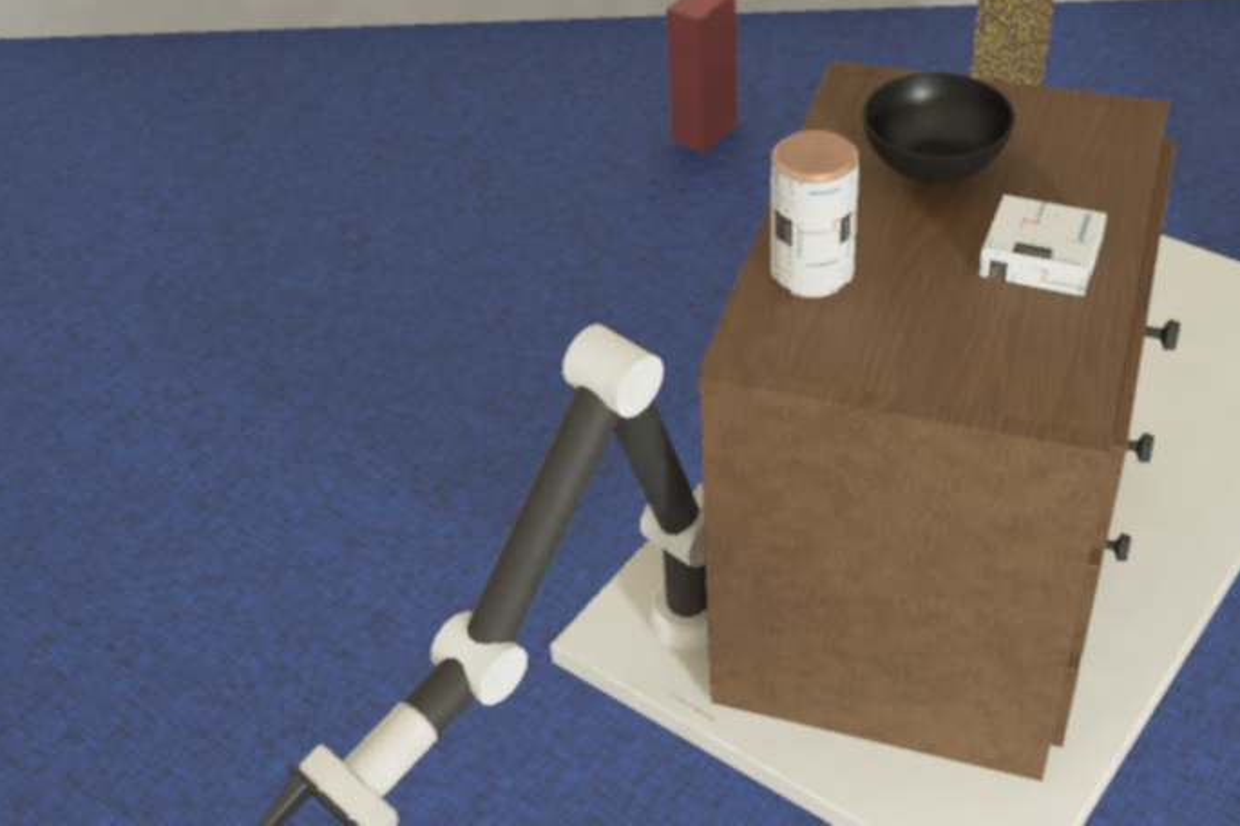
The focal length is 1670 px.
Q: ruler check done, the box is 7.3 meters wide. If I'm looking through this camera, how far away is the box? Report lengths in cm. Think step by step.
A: 7.3 meters can't be right, so I'll go by the picture.
Actual size ≈ 8.5 cm
Endpoints: (988, 233), (1096, 255)
Size in the image = √((1096 − 988)² + (255 − 233)²) = 110 px
Depth = focal length × actual size / size in the image = 1670 × 8.5 / 110 = 129.0 cm
